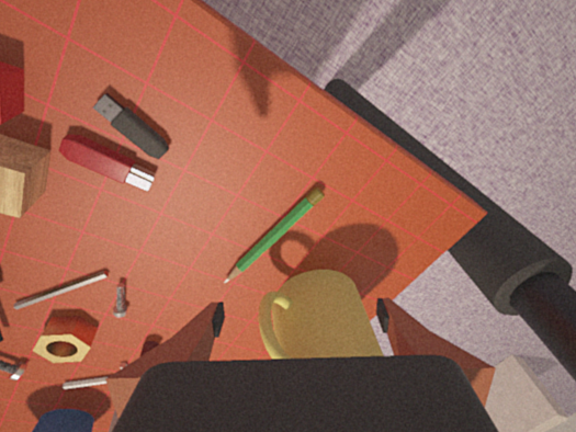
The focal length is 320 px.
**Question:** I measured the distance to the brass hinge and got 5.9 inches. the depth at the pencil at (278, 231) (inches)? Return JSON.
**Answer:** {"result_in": 10.4}

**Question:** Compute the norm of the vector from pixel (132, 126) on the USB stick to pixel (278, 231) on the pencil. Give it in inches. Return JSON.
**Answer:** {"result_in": 5}

